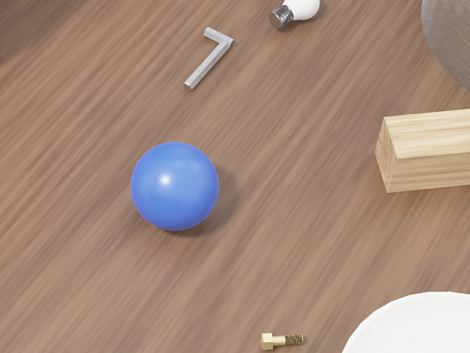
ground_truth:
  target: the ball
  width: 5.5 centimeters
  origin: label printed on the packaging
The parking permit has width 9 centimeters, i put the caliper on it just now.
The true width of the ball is 5.5 centimeters.
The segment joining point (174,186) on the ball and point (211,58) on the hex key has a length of 15.5 centimeters.
